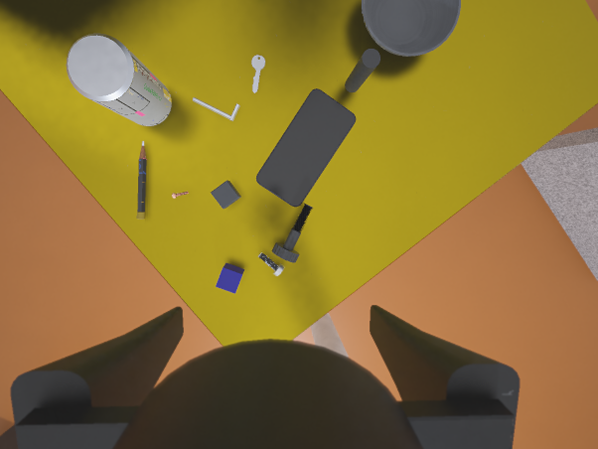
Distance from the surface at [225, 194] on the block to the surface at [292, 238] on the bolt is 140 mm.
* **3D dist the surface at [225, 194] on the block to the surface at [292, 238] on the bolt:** 140 mm
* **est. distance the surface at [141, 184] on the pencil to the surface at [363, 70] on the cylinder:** 415 mm
